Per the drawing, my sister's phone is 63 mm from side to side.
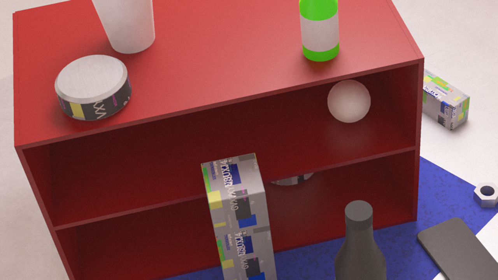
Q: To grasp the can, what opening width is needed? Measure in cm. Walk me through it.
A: Depth ≈ 99.0 cm
Edge pixels: (58, 99), (128, 76)
Apparent size = √((128 - 58)² + (99 - 76)²) = 74 px
Focal length ≈ 870 px
Actual size = depth × apparent size / focal length = 99.0 × 74 / 870 = 8.4 cm
